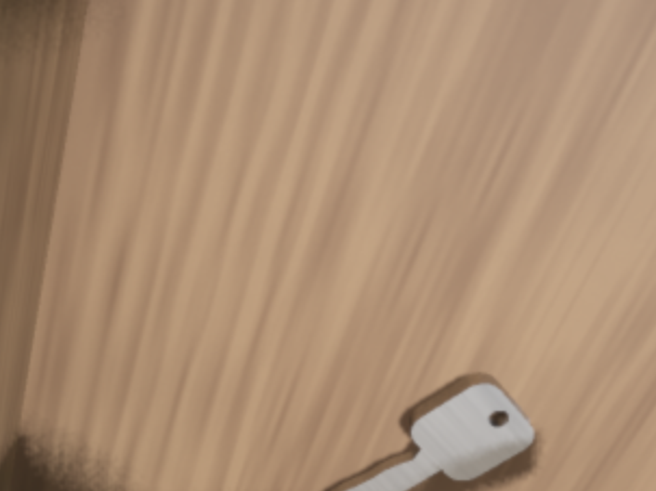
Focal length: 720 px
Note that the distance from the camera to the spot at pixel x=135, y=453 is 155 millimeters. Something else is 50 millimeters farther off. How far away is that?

205 millimeters

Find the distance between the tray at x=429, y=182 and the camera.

129 millimeters

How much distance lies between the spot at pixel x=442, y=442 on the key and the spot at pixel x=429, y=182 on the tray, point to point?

57 millimeters

